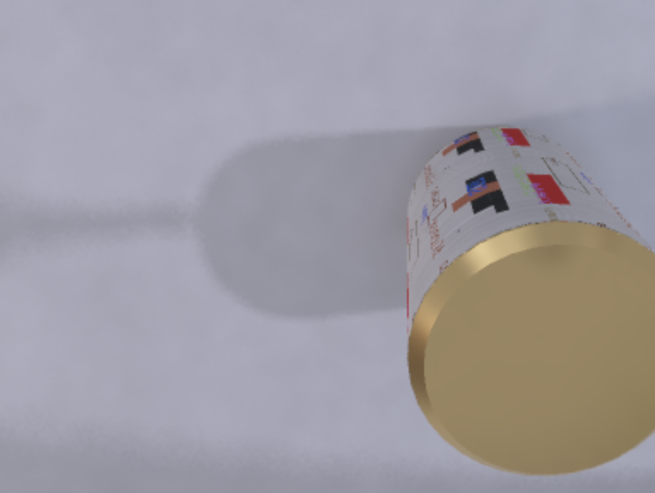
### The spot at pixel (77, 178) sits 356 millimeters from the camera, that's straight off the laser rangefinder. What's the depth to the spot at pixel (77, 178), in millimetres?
356 millimeters

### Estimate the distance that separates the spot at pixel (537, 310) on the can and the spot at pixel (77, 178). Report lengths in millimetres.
244 millimeters

